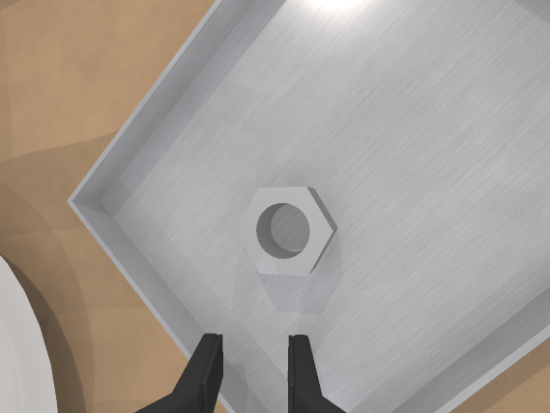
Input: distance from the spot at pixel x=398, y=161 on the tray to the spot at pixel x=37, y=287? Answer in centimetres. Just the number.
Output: 20.5
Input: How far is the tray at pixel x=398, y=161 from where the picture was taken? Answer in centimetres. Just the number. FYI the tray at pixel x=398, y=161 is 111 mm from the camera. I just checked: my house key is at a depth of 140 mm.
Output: 11.1
